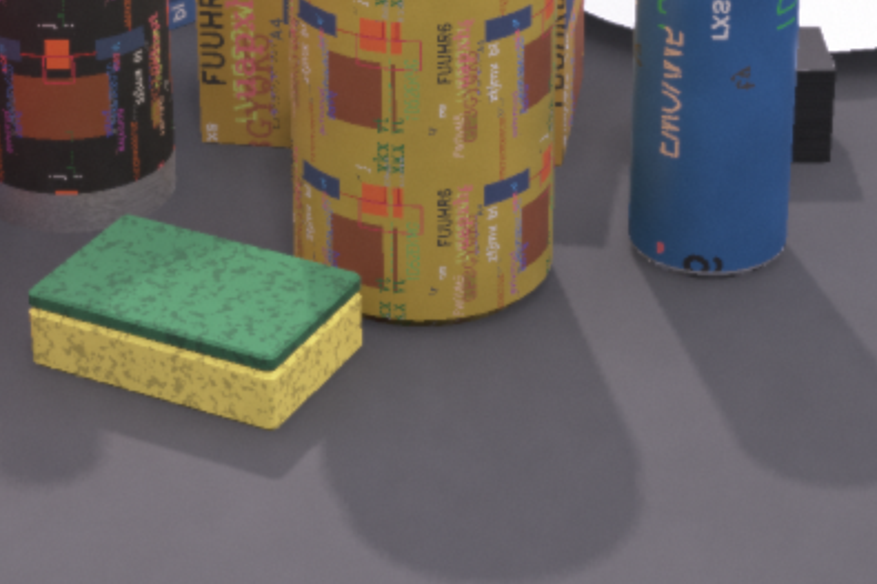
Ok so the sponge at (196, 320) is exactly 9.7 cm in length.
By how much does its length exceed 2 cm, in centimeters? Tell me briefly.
It works out to 7.7 cm.
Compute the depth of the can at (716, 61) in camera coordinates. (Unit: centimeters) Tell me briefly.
90.5 cm.
